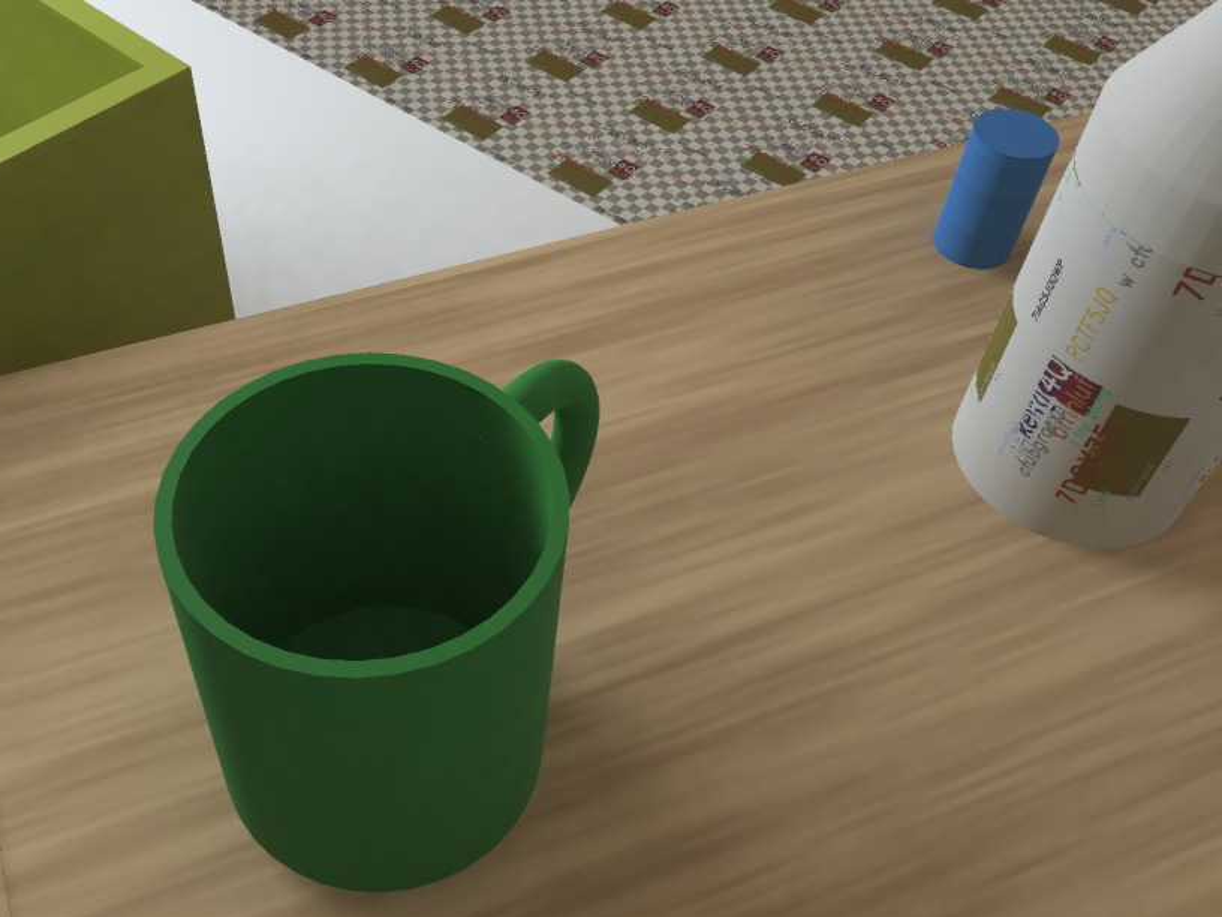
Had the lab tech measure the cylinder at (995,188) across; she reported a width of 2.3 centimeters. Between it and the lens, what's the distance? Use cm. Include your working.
Physical size = 2.3 cm (given)
Opposite edges: (955, 173), (1032, 203)
Apparent size = √((1032 − 955)² + (203 − 173)²) = 83 px
Focal length ≈ 1270 px
Distance from the camera = focal length × physical size / apparent size = 1270 × 2.3 / 83 = 35.2 cm
